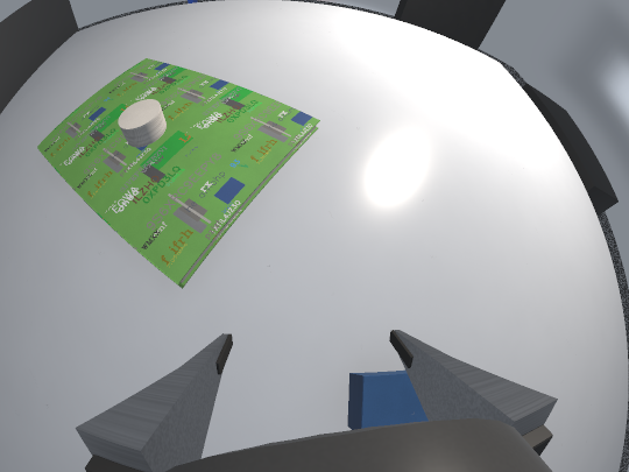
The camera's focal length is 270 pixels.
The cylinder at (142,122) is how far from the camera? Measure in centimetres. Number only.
16.1
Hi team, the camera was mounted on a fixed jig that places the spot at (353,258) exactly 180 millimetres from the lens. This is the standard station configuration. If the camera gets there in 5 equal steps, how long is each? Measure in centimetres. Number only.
3.6
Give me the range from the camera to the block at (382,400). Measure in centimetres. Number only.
12
